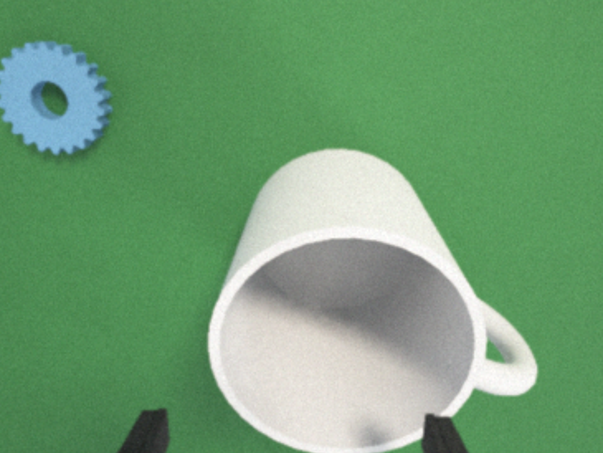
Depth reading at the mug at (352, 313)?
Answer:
21.6 cm
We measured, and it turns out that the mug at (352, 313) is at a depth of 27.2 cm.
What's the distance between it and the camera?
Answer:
27.2 cm
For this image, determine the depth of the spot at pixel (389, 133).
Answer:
24.2 cm
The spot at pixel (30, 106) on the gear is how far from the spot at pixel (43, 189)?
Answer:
4.9 cm
